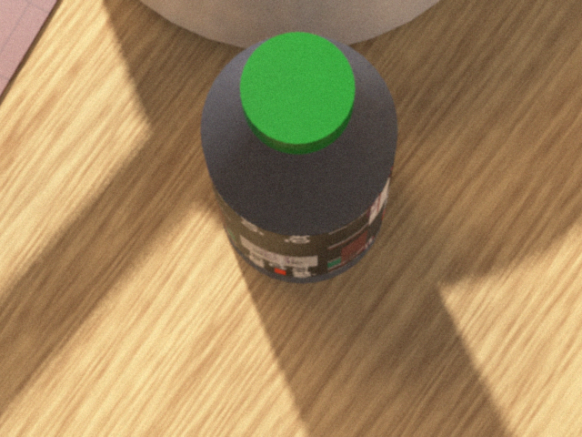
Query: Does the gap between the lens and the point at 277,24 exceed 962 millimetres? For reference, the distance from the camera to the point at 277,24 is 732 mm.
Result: no
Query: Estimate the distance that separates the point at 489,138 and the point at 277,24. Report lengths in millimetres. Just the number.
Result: 101
